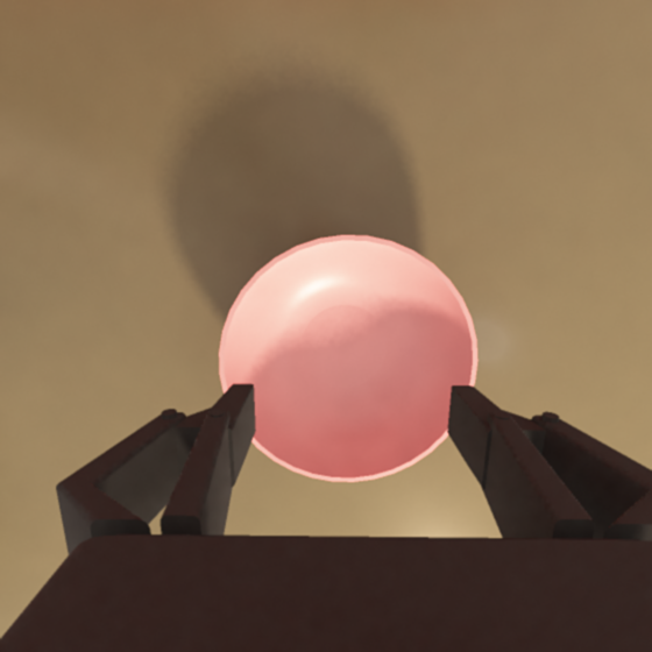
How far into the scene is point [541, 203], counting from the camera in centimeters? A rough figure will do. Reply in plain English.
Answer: About 26 centimeters from the camera.
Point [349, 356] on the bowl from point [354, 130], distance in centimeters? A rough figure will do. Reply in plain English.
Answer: Around 16 centimeters, point to point.
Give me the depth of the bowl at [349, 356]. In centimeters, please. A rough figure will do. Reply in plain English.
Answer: That's 28 centimeters.
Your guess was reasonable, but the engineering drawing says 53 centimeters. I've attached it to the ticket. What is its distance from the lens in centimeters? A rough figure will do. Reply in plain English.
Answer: It's 53 centimeters away.
